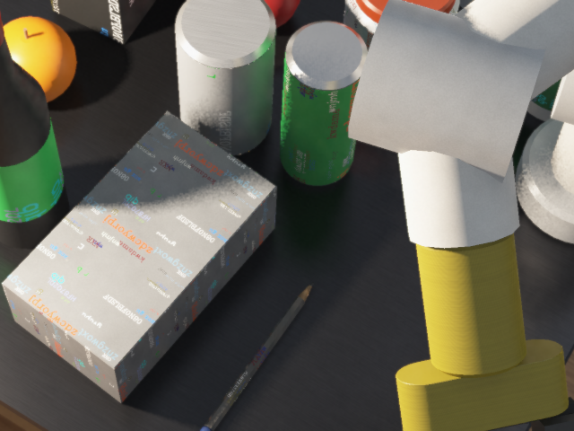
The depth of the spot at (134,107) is 103.4 cm.
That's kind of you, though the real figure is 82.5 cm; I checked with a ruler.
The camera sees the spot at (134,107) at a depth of 82.5 cm.
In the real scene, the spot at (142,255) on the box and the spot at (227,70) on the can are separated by 10.5 cm, point to point.
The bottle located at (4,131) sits 67.7 cm from the camera.
